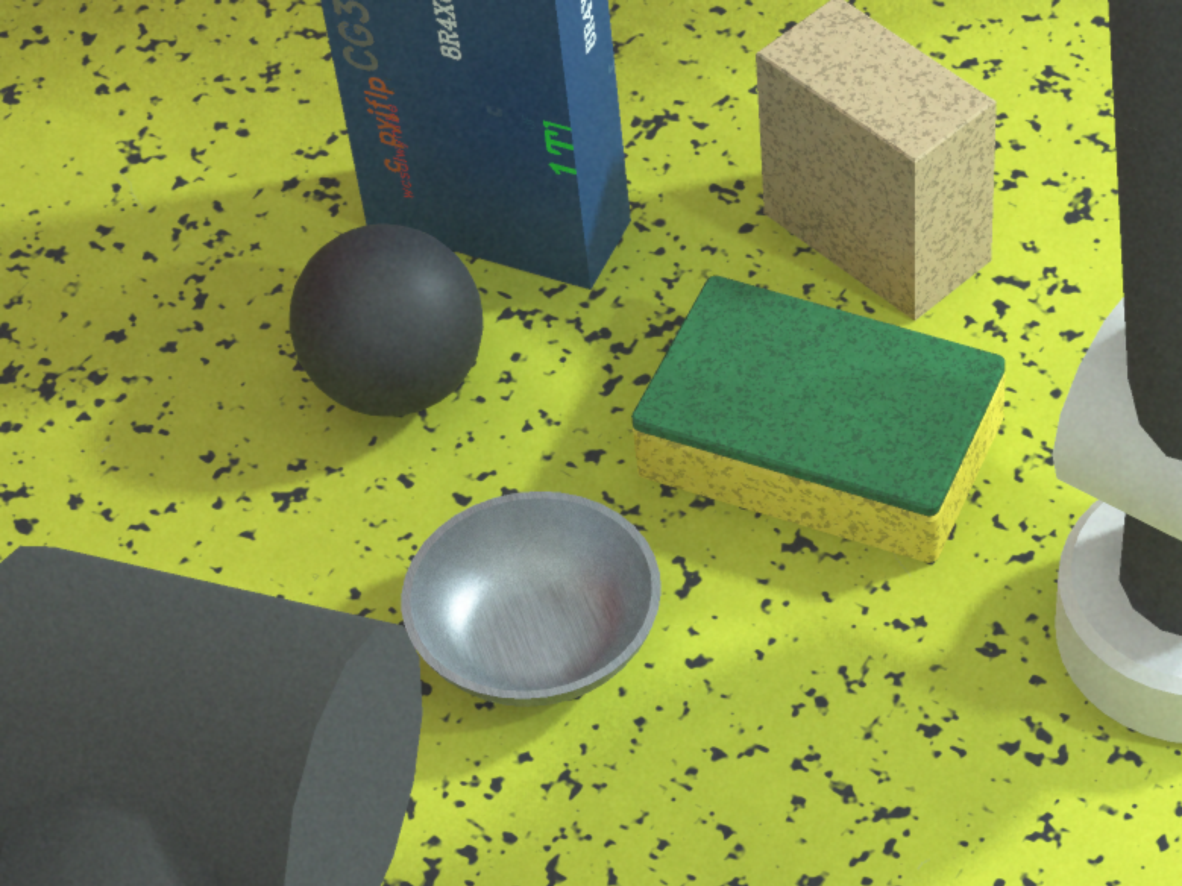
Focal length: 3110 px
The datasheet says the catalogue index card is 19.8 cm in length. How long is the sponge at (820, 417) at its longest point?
11.7 cm or so.
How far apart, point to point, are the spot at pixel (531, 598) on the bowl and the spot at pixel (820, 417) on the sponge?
Somewhere around 11.5 cm.
